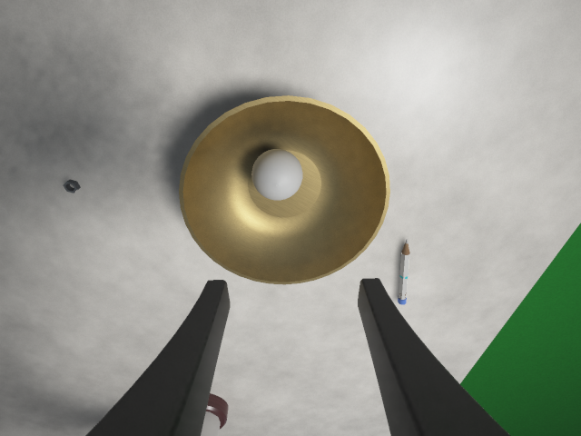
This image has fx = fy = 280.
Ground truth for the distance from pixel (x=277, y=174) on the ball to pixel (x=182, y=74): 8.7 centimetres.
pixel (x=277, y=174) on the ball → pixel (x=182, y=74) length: 8.7 centimetres.
